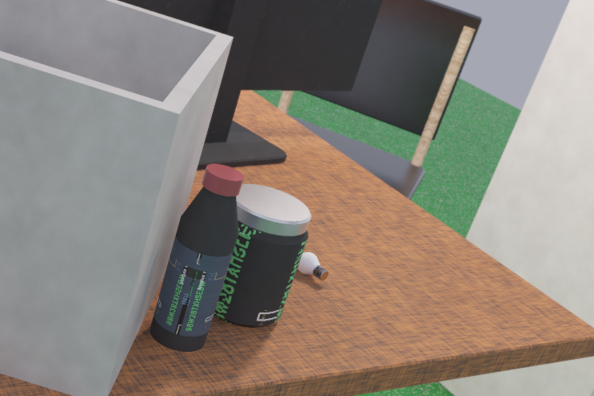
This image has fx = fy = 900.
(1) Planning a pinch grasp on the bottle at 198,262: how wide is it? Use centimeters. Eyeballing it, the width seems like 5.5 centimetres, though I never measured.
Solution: 4.6 centimetres
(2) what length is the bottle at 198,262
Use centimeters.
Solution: 15.4 centimetres
